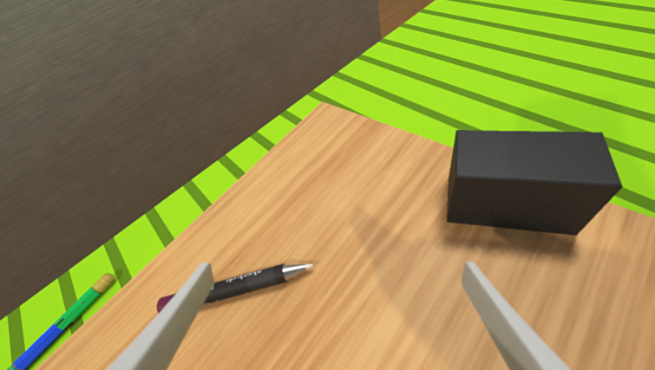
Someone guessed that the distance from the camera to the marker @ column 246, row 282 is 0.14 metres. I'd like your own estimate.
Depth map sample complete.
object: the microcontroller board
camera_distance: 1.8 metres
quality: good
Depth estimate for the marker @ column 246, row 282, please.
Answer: about 0.186 metres
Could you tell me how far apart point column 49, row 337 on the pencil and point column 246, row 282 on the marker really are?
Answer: about 0.141 metres
